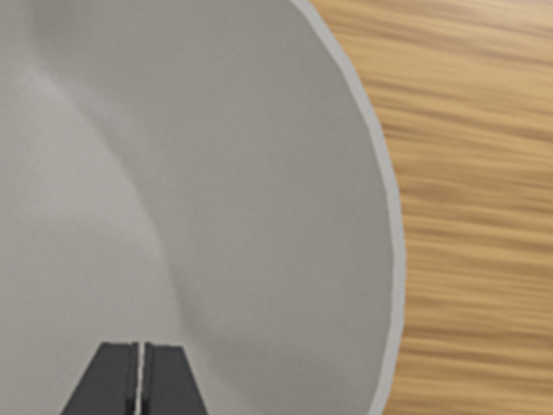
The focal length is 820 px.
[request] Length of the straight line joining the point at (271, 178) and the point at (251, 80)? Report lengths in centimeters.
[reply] 2.5
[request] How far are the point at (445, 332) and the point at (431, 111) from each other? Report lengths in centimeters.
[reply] 6.2
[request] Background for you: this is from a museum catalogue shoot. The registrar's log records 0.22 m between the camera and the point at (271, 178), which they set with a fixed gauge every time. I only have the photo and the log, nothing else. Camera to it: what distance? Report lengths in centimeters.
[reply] 22
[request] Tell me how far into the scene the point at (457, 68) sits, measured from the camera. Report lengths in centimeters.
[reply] 26.3
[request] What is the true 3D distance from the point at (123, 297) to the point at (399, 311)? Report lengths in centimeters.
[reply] 7.3
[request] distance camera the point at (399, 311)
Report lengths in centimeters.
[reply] 20.4
